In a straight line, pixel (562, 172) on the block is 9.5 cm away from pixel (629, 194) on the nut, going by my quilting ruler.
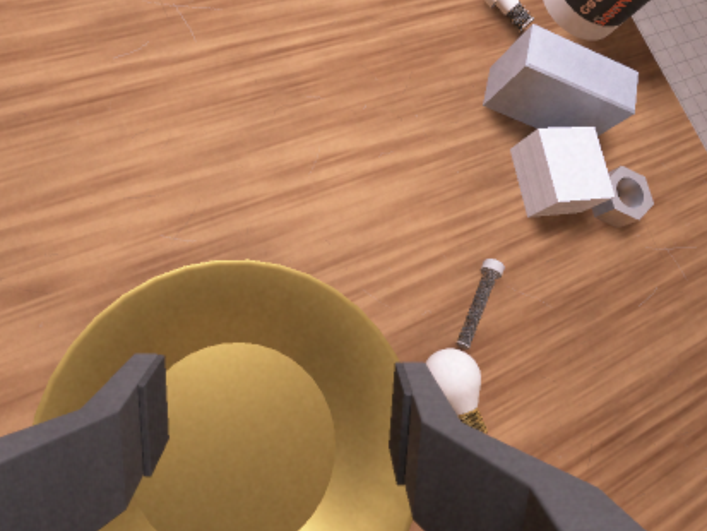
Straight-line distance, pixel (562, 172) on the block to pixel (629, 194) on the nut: 9.5 cm.
